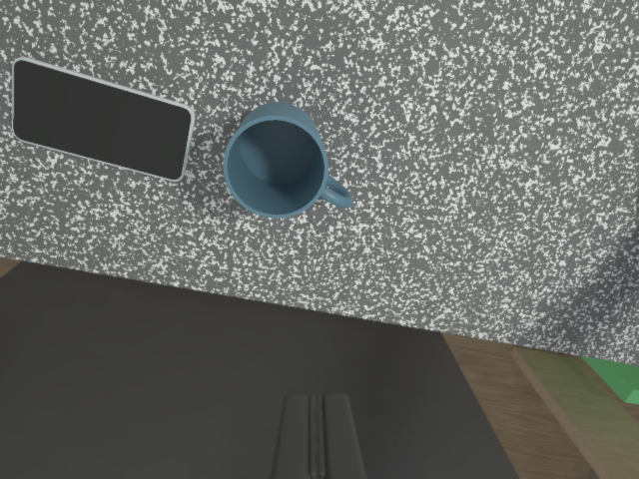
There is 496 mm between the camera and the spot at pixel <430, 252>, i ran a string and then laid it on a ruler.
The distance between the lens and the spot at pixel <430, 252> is 496 mm.
